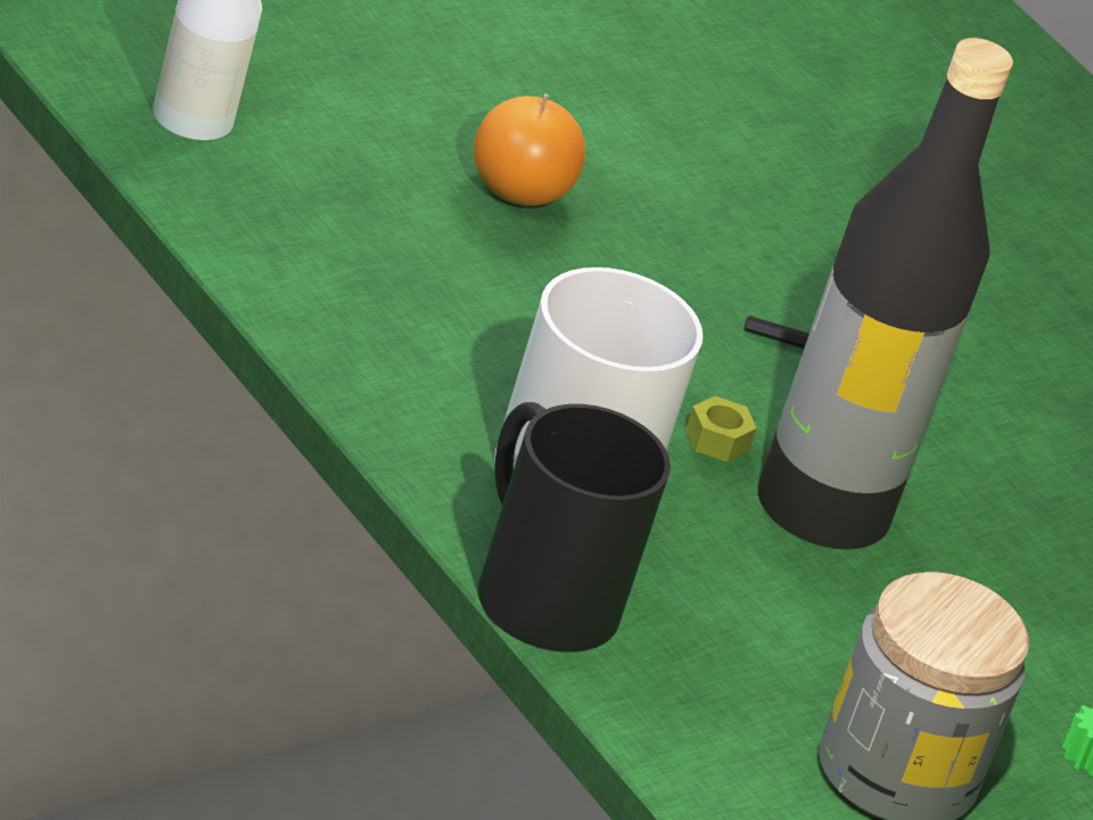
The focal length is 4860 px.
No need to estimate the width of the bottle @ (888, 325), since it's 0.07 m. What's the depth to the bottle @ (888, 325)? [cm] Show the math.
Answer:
Real size ≈ 7.0 cm (from the question)
Edges: (833, 268), (967, 315)
Size in the image = √((967 - 833)² + (315 - 268)²) = 142 px
Distance = focal length × real size / size in the image = 4860 × 7.0 / 142 = 239.6 cm
